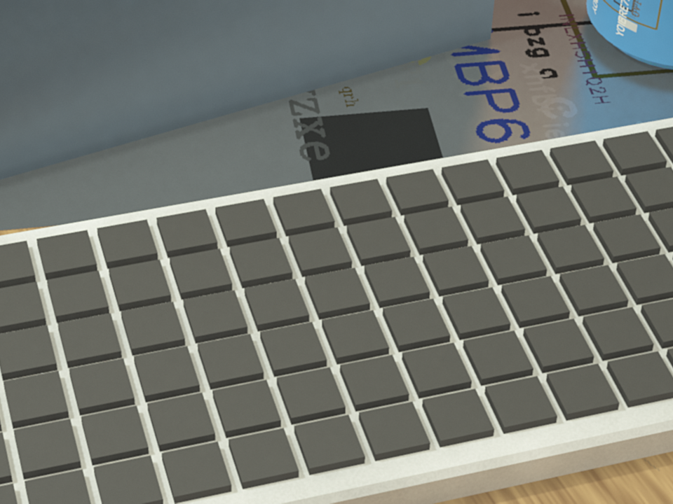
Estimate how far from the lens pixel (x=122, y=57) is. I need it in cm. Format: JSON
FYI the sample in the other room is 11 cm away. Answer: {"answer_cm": 59.2}
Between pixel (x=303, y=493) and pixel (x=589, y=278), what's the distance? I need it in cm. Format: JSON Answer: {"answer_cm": 12}
